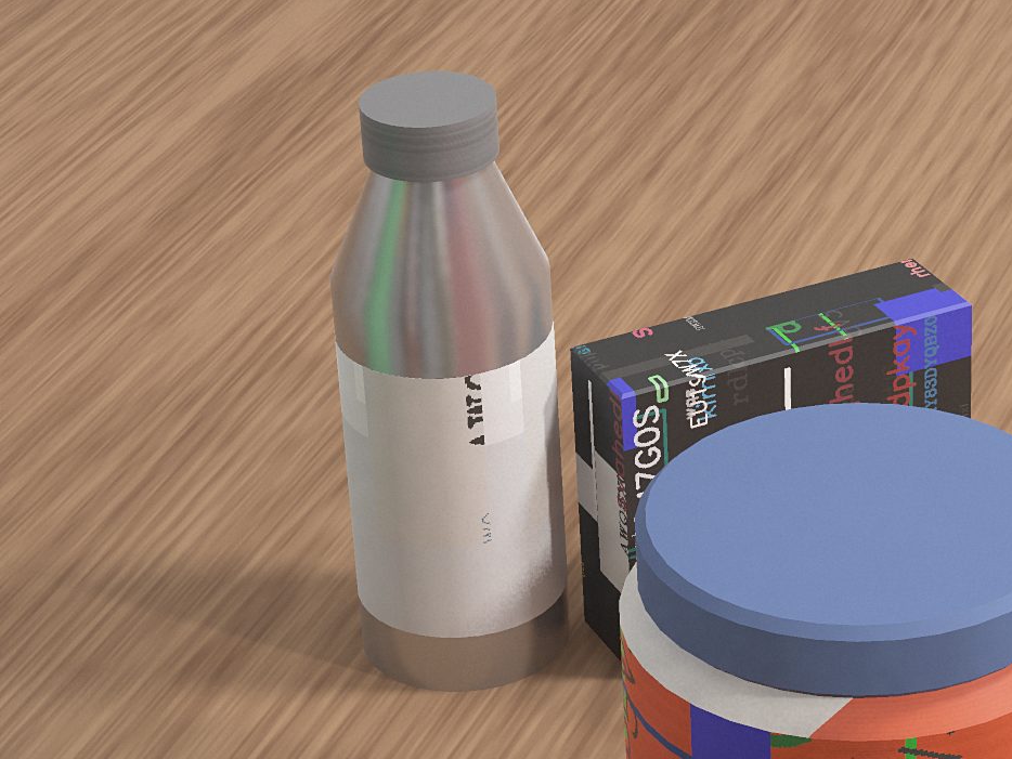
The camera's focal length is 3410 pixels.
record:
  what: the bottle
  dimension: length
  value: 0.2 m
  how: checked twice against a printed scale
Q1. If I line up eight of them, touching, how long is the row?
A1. 1.6 m.

